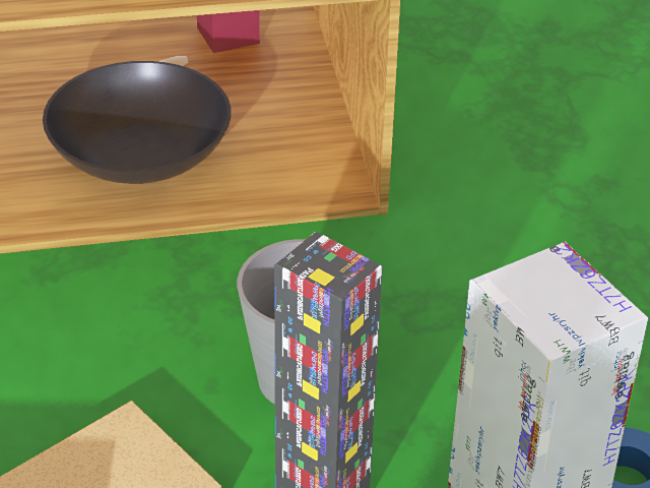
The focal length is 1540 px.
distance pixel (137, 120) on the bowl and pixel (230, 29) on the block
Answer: The direct distance between pixel (137, 120) on the bowl and pixel (230, 29) on the block works out to 13.1 cm.
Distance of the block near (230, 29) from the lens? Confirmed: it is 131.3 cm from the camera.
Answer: The block near (230, 29) is at a depth of 131.3 cm.
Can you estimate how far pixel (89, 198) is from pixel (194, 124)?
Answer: The vector from pixel (194, 124) to pixel (89, 198) has a length of 11.2 cm.
